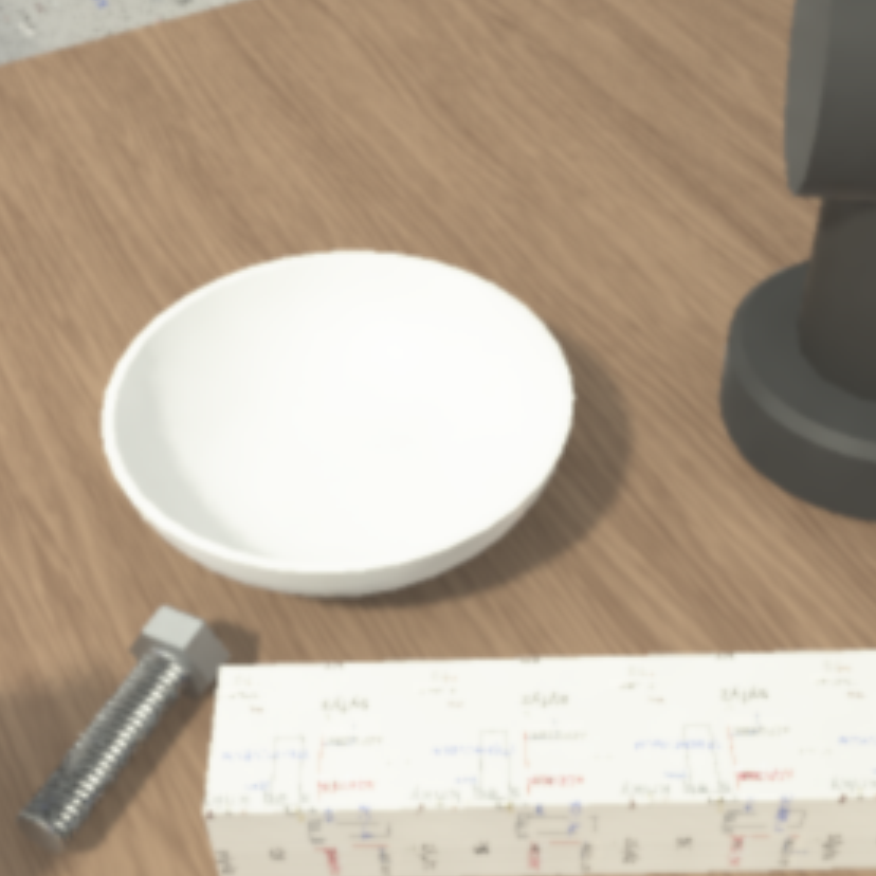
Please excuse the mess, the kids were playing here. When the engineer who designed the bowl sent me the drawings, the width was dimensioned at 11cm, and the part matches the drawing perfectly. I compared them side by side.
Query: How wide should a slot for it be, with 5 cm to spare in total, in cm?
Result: 16
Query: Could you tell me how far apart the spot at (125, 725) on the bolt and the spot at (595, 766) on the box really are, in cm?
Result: 9.9
